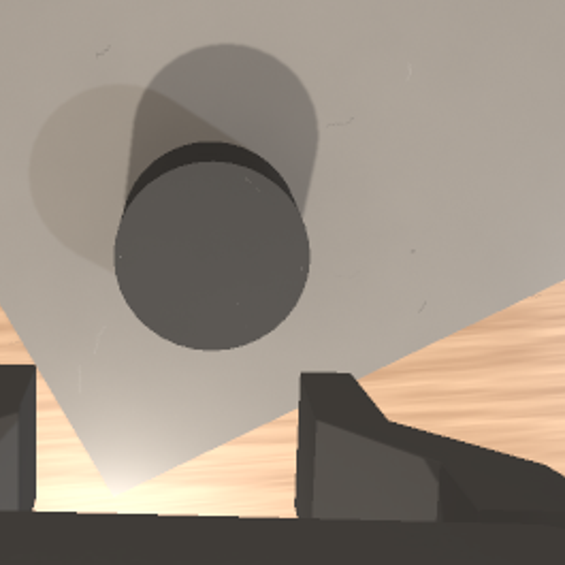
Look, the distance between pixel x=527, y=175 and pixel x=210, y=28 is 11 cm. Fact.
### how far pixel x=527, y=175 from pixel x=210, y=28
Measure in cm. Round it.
11 cm.

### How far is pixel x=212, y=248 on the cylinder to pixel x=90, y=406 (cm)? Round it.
8 cm.

